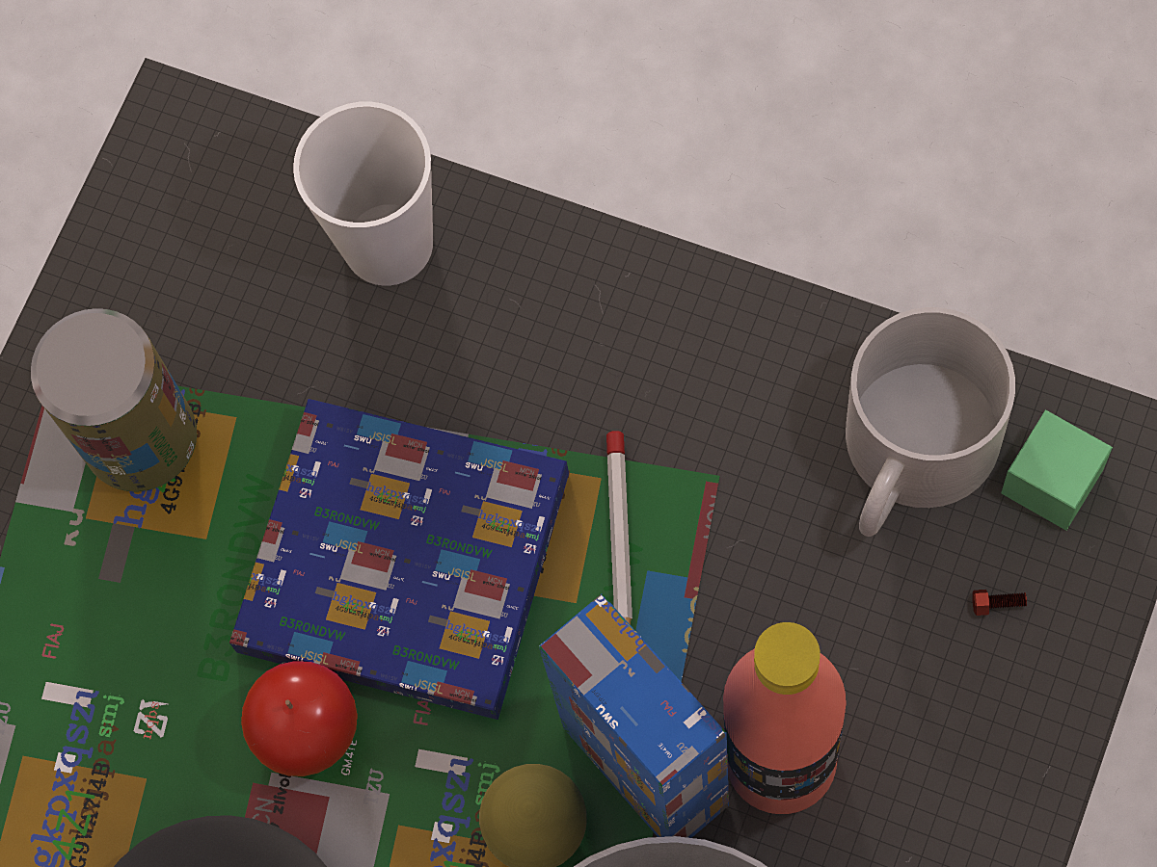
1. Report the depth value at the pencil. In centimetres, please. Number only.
146
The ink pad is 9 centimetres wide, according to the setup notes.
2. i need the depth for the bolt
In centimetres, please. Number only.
143
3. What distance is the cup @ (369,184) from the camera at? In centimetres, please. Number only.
151
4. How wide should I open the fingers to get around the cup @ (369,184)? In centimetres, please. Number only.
7
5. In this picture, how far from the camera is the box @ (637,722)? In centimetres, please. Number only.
125
